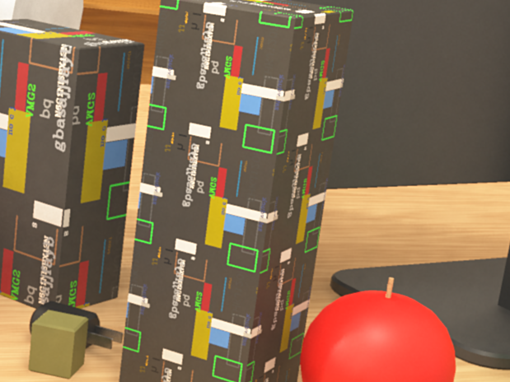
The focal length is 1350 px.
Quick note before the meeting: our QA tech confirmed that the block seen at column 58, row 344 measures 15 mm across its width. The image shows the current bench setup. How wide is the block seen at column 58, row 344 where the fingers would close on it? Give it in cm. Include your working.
Actual span ≈ 1.5 cm (given)
No estimate is needed, so the answer is 1.5 cm.
